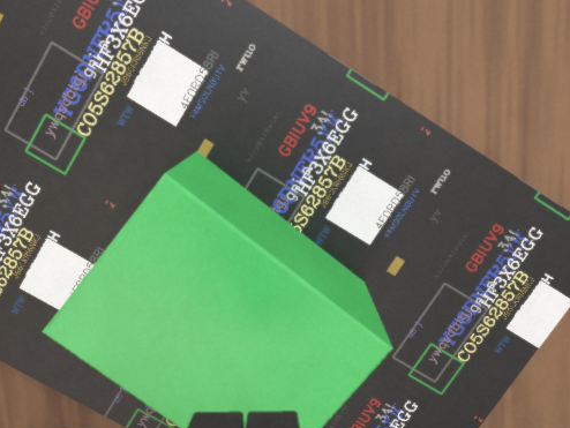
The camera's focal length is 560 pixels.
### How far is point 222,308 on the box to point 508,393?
approx 0.13 meters

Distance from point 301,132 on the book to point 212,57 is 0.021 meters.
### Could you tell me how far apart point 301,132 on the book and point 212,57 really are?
According to the information above, 0.021 meters.

